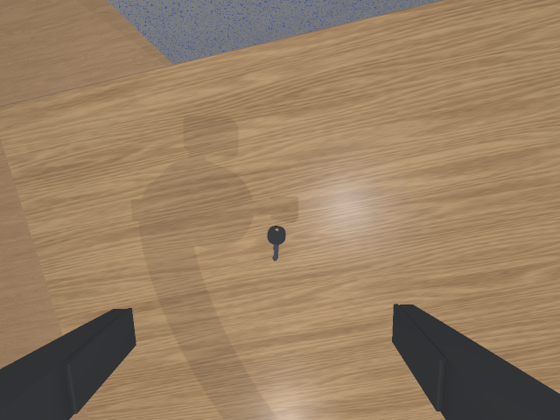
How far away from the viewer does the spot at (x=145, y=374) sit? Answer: The scene depth at the spot at (x=145, y=374) is 11.7 inches.
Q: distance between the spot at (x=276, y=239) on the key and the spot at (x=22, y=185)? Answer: In the real scene, the spot at (x=276, y=239) on the key and the spot at (x=22, y=185) are separated by 11.1 inches, point to point.
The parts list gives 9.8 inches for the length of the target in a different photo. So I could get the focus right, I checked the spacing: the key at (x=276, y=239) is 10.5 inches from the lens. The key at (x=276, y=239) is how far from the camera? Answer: The z-distance from the camera to the key at (x=276, y=239) is 10.5 inches.
